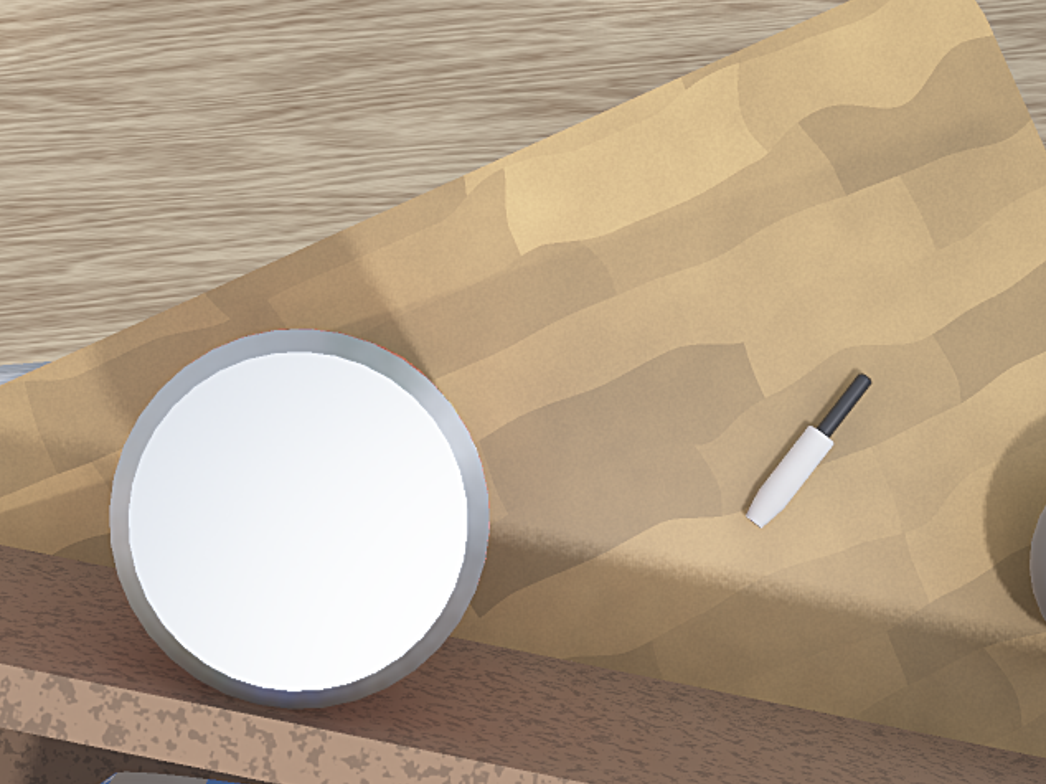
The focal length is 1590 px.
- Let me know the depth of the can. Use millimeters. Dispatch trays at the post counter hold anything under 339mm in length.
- 272mm.
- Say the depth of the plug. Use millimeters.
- 387mm.
